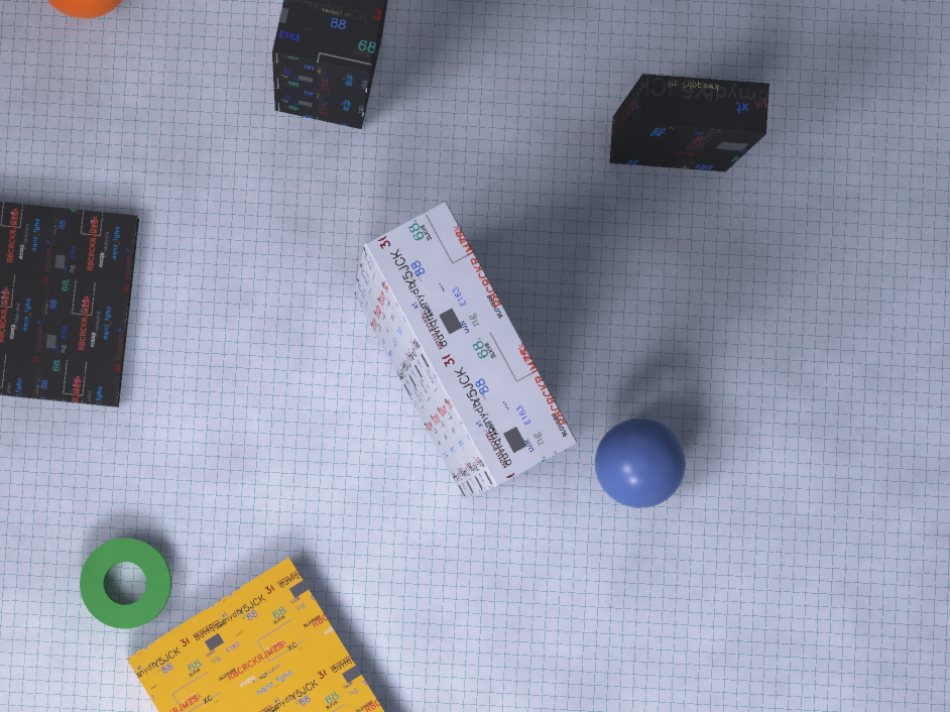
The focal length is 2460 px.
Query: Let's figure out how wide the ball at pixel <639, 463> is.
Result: 0.07m
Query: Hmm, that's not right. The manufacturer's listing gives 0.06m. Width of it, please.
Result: 0.06m
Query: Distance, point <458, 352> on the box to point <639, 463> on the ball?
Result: 0.26m
